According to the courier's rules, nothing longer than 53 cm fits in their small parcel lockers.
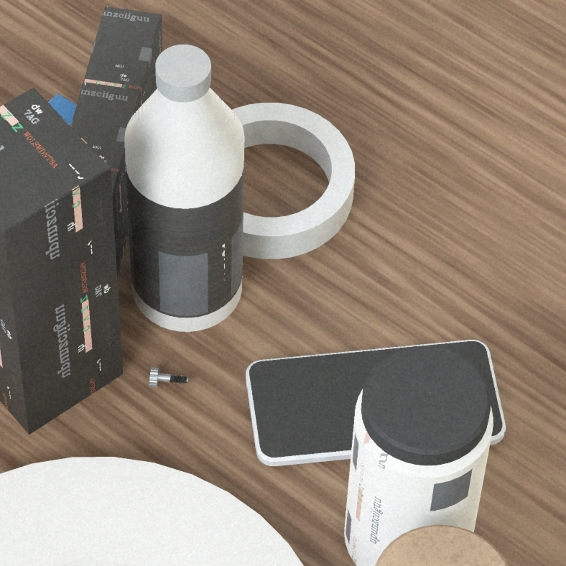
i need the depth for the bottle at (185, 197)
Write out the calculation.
Physical size ≈ 6.6 cm
Edge pixels: (126, 188), (243, 188)
Apparent size = 243 - 126 = 117 px
Focal length ≈ 2380 px
Depth = focal length · physical size / apparent size = 2380 · 6.6 / 117 = 134.3 cm
